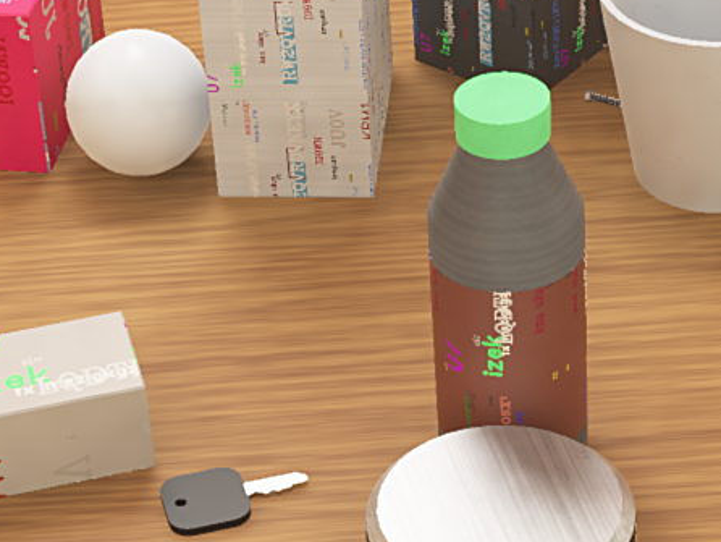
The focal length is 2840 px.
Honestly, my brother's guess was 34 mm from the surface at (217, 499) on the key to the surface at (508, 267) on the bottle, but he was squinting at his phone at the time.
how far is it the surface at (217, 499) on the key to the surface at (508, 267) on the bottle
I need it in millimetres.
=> That's roughly 134 mm.
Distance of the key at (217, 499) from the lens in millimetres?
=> About 950 mm from the camera.
